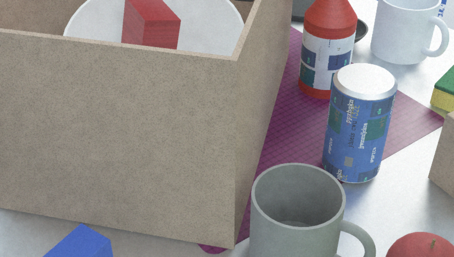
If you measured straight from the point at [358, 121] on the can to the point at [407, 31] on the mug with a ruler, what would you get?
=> 28.2 cm
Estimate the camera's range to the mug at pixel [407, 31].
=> 82.3 cm
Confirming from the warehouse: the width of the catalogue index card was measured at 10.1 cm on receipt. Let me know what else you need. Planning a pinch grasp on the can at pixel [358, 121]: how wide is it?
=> 6.3 cm
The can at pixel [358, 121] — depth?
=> 60.2 cm
